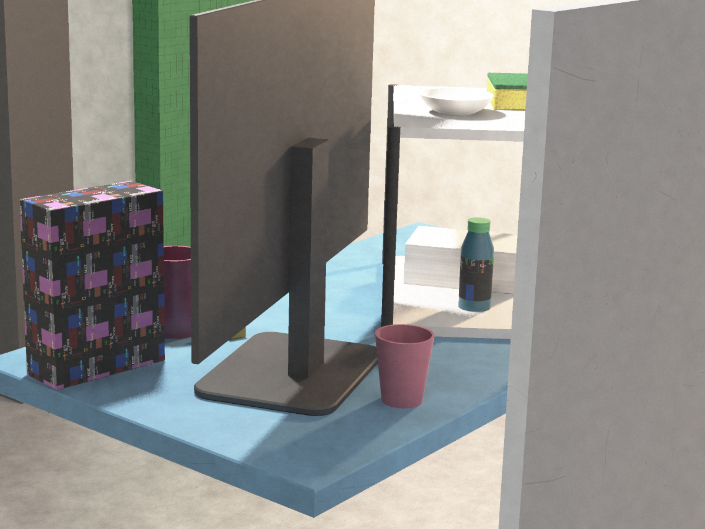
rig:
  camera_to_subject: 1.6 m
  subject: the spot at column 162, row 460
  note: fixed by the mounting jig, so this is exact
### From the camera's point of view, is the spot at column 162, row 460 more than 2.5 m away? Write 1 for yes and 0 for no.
0

